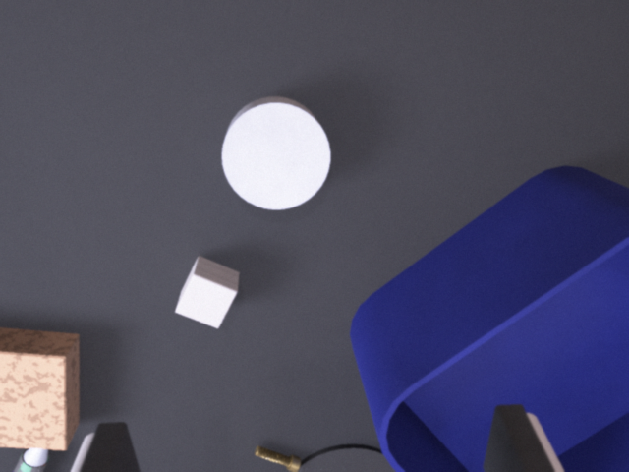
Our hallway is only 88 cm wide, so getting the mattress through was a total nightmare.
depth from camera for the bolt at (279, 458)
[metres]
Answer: about 0.326 meters
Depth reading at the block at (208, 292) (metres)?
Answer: about 0.26 meters
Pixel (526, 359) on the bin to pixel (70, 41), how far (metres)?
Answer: about 0.302 meters
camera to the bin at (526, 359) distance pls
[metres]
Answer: about 0.32 meters
